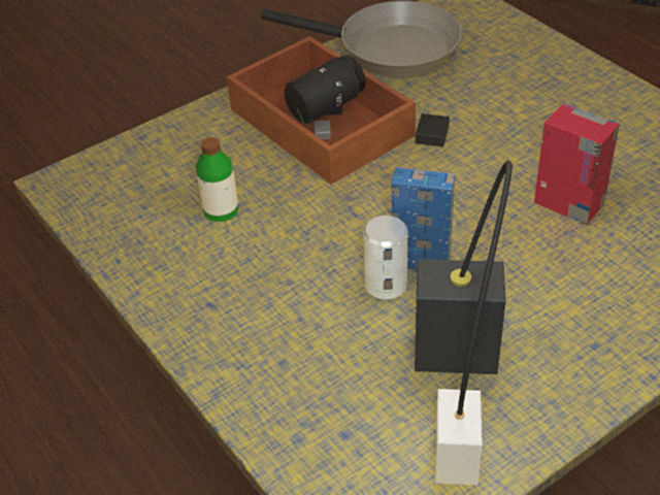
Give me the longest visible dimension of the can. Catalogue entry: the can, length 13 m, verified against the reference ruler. 13 m can't be right. It looks like about 13 cm.
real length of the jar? ~15 cm.
